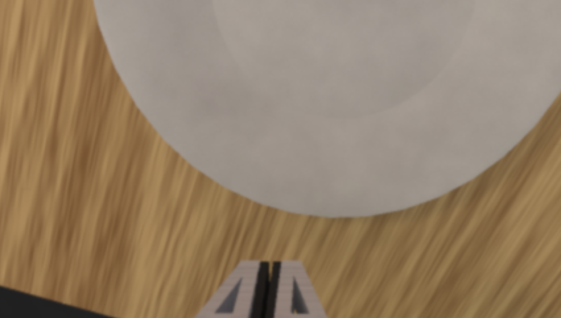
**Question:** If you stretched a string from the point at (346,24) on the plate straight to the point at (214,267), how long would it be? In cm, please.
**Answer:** 15.4cm

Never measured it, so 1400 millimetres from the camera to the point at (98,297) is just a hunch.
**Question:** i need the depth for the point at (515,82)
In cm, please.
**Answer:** 22.2cm

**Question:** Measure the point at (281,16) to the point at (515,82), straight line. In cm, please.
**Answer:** 11.1cm

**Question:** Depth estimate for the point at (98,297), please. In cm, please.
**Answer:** 30.1cm

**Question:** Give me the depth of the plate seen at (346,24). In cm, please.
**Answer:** 23cm

